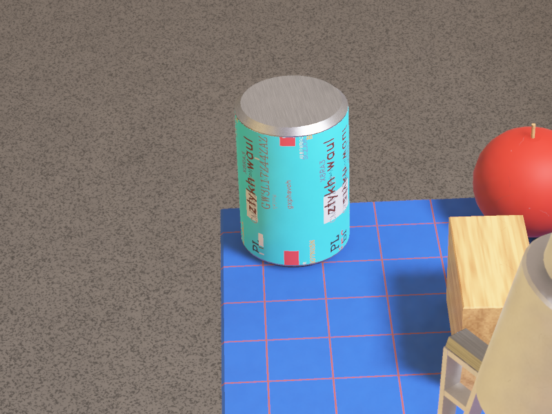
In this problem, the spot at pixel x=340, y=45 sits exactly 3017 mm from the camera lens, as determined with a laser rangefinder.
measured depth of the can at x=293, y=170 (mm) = 995
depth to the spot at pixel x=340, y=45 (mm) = 3017
